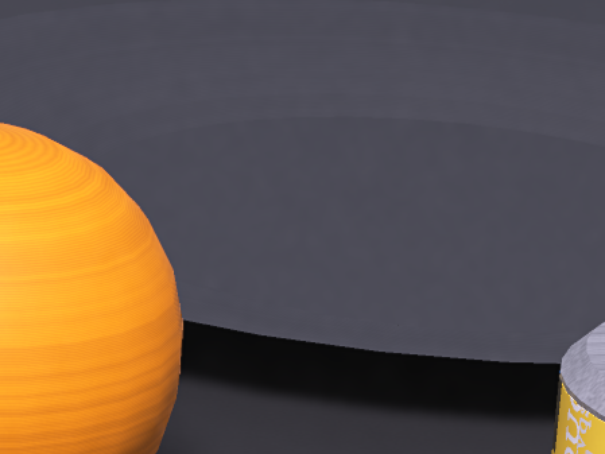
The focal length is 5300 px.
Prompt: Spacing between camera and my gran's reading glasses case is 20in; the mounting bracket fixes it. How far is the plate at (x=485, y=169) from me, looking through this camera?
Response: Around 43.7in.

